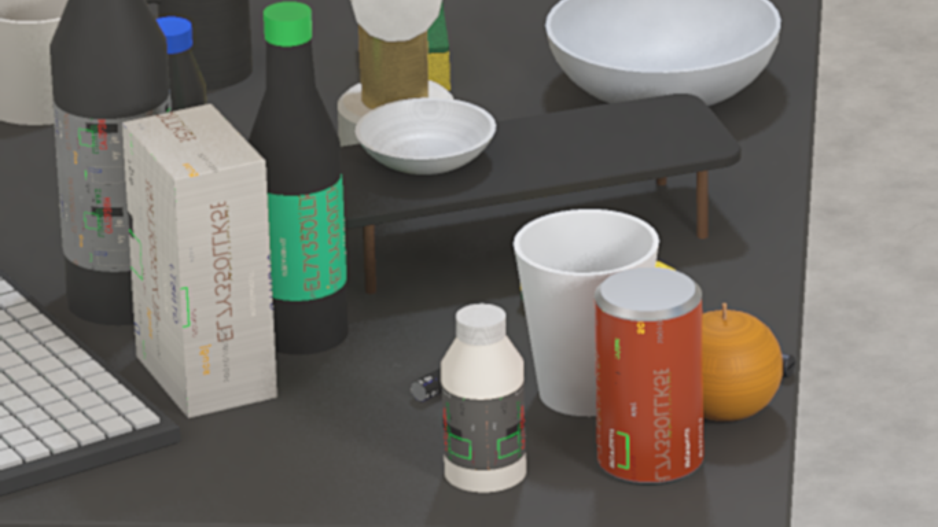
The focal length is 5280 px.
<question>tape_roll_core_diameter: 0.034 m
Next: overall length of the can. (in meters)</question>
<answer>roughly 0.13 m</answer>
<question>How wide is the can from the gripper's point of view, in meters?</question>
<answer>roughly 0.06 m</answer>
